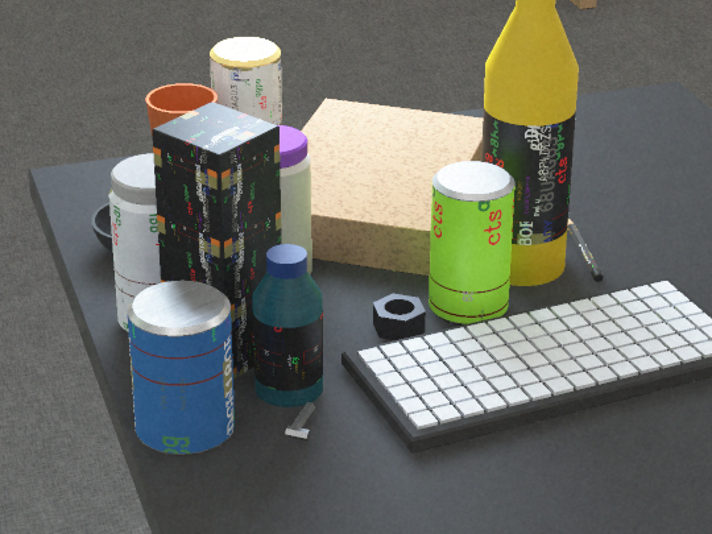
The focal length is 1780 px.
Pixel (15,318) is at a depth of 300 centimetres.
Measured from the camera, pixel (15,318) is 300 centimetres away.
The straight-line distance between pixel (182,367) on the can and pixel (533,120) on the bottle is 38 centimetres.
